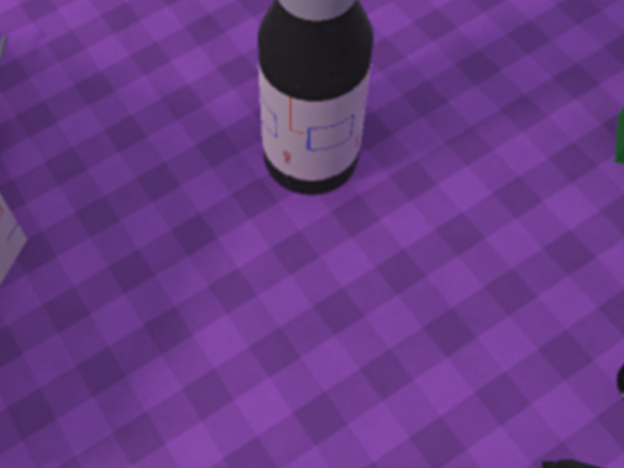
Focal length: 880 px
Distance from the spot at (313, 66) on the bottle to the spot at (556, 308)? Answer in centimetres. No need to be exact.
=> 16 cm
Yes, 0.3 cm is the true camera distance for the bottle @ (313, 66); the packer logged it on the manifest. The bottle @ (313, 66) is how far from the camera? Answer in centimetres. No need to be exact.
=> That 0.3 cm doesn't fit this picture. I'd estimate 33 cm.
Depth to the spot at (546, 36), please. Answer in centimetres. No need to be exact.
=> 46 cm
